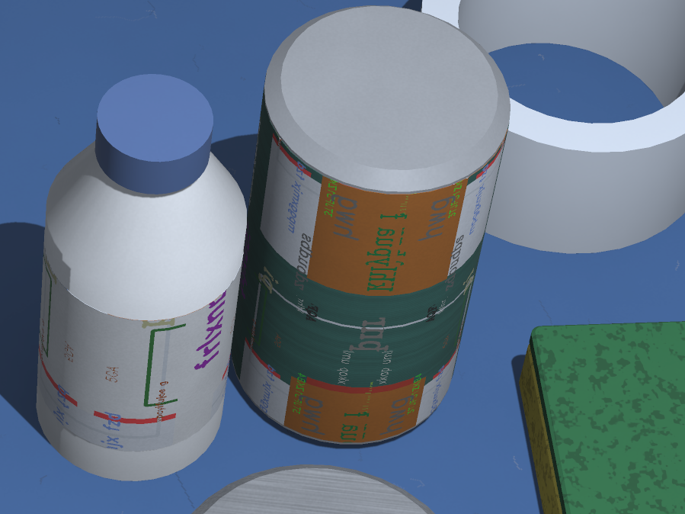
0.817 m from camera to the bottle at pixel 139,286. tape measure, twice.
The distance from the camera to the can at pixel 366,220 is 0.818 m.
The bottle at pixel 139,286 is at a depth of 0.817 m.
